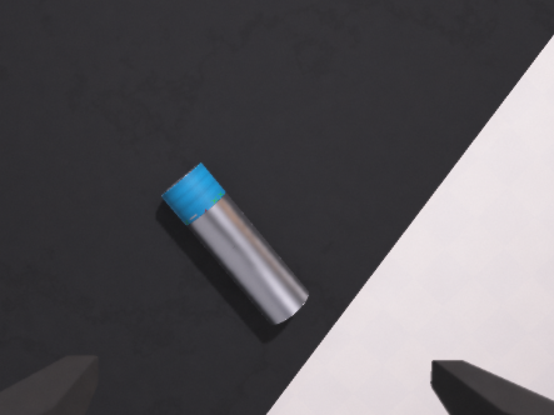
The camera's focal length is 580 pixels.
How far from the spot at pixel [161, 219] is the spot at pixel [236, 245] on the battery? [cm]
3.8
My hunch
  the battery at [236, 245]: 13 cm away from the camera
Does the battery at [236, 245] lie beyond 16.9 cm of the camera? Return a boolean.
True
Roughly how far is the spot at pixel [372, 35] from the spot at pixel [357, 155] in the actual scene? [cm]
4.9
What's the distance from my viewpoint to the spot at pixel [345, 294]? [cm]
25.7
